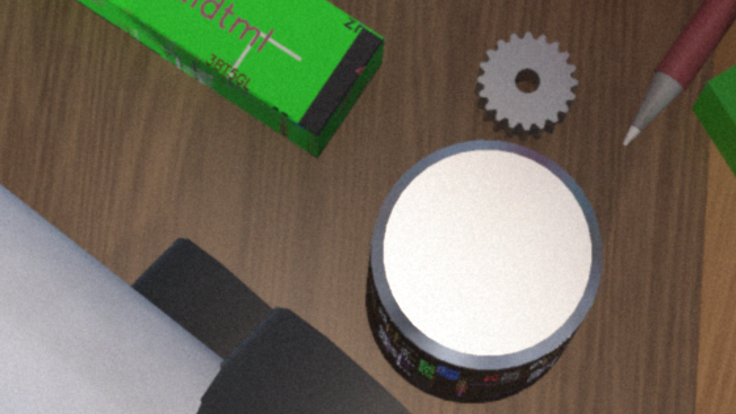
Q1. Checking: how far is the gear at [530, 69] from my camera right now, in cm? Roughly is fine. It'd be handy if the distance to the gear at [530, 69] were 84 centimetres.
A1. 112 centimetres.

